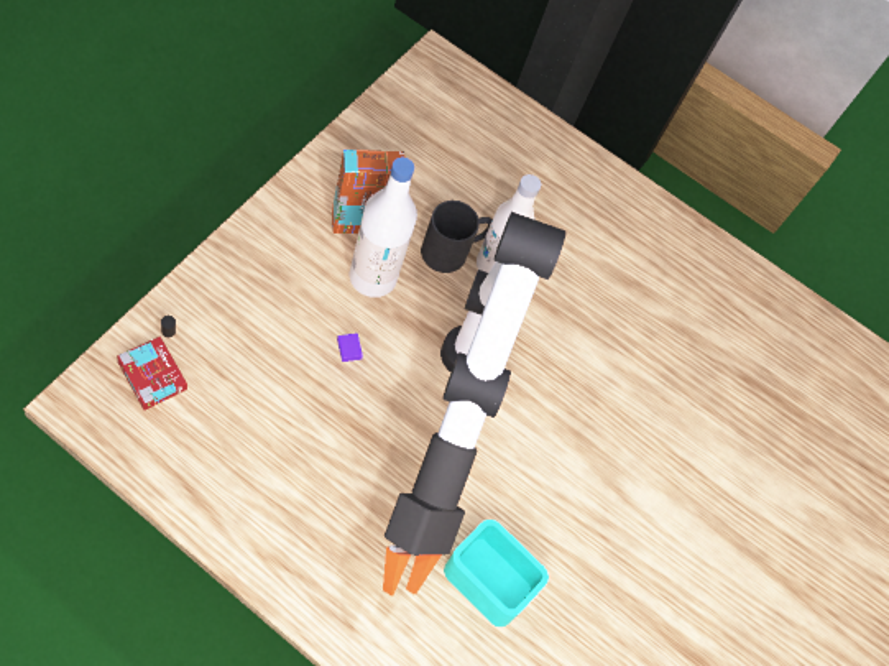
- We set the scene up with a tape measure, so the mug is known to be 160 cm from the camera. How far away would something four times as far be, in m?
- 6.4 metres
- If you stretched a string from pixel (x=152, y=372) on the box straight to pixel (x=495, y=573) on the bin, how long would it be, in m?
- 0.49 metres
